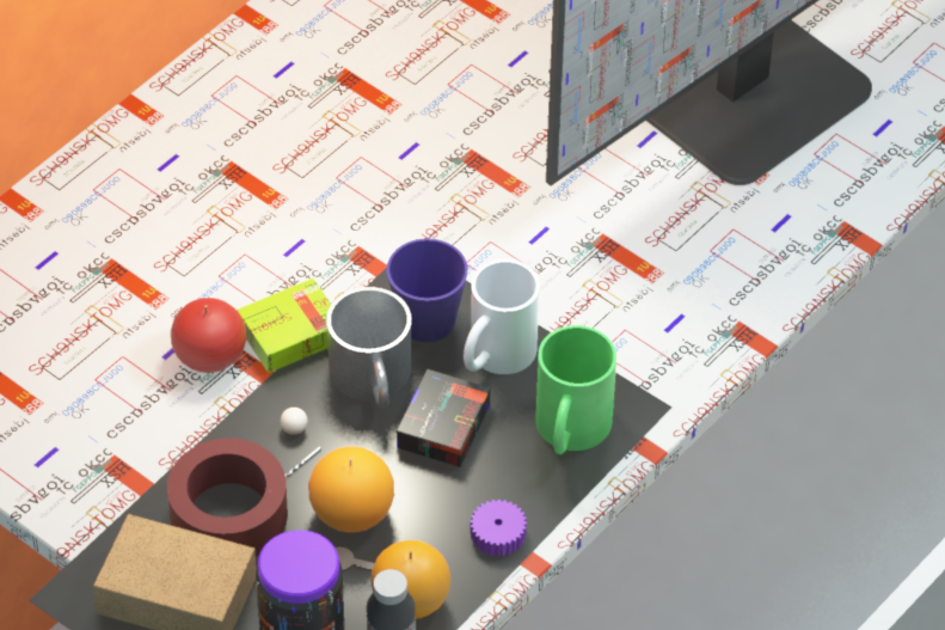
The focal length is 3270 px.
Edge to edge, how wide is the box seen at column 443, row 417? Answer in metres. 0.07 m
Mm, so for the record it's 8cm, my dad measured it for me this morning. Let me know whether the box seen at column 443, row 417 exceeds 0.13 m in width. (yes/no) no
